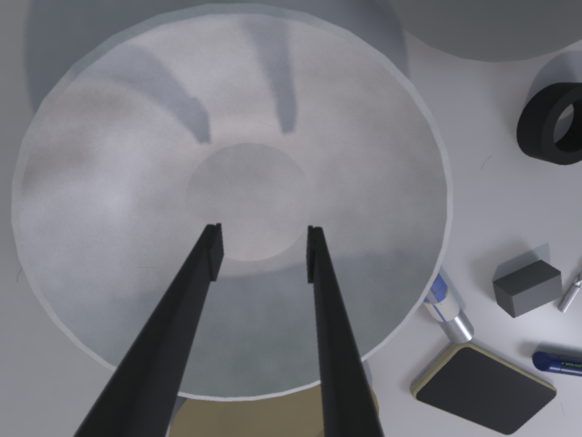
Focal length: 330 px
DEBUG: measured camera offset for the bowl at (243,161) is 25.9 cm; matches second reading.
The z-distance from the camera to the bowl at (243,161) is 25.9 cm.
